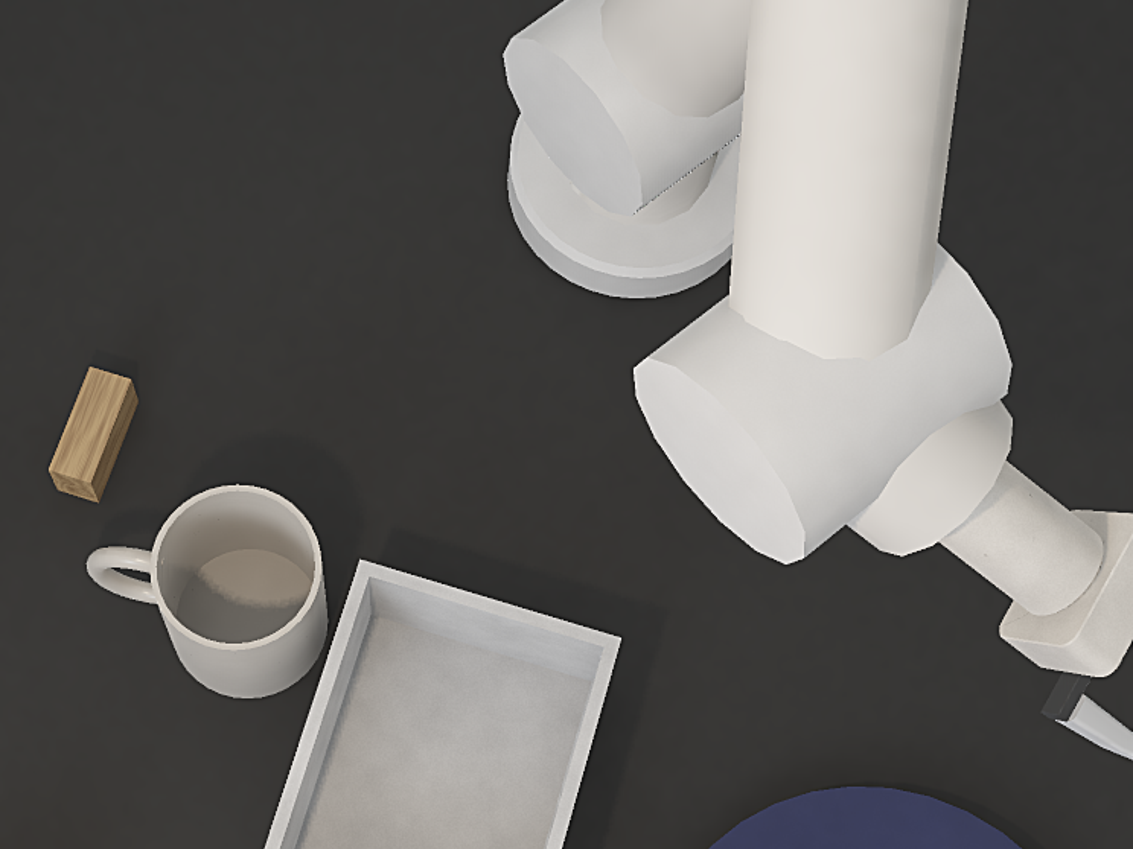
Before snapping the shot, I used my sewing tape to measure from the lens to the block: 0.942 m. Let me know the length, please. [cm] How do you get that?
Distance from the camera ≈ 94.2 cm (given)
Edge pixels: (70, 493), (117, 375)
Size in the image = √((117 − 70)² + (493 − 375)²) = 127 px
Focal length ≈ 2220 px
True size = distance from the camera × size in the image / focal length = 94.2 × 127 / 2220 = 5.4 cm
